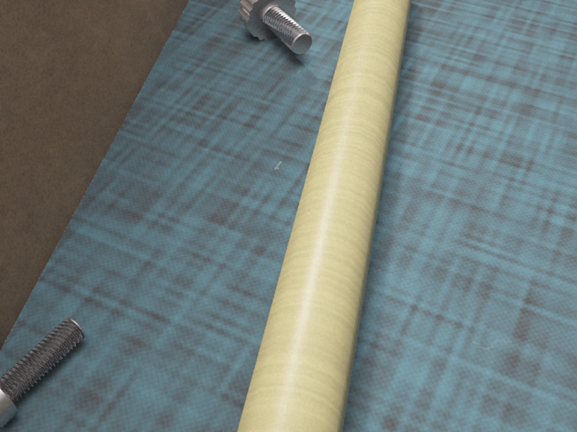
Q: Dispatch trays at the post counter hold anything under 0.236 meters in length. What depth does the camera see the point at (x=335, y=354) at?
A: 0.175 meters or so.
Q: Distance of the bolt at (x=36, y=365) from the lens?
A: That's 0.188 meters.
